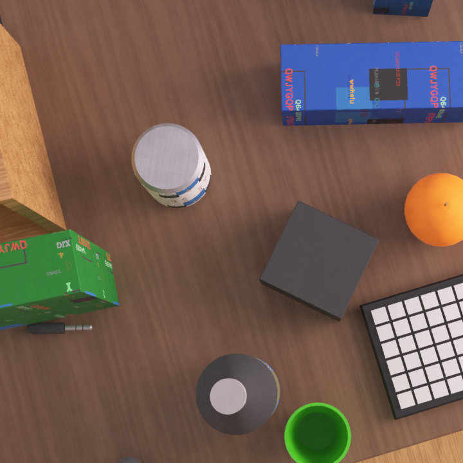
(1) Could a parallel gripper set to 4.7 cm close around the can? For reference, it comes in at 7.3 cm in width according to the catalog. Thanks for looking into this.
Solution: No.
